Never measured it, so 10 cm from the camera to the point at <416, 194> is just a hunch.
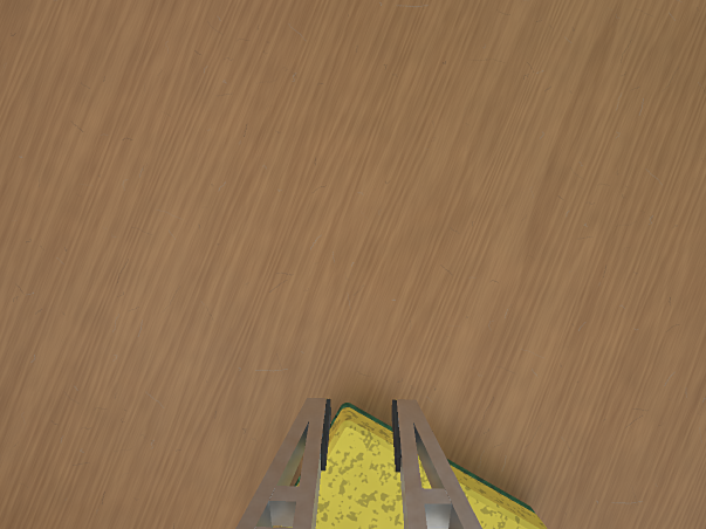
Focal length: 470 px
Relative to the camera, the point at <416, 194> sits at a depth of 22 cm.
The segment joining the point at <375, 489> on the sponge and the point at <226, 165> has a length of 16 cm.
